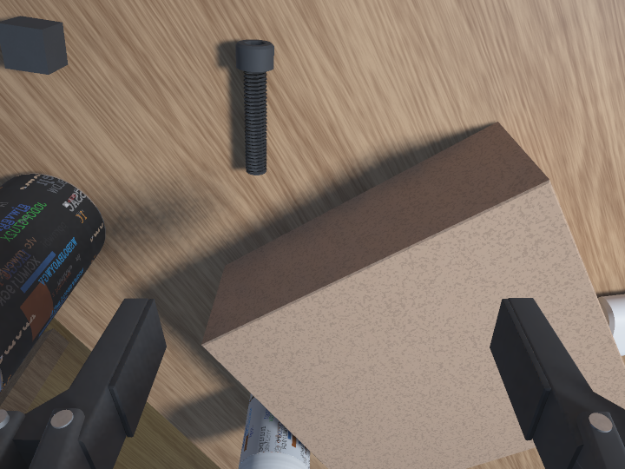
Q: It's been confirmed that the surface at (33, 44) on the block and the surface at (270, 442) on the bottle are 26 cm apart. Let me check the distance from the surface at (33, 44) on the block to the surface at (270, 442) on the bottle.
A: 26 cm.
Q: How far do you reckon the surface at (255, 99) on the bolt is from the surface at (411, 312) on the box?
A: 13 cm.
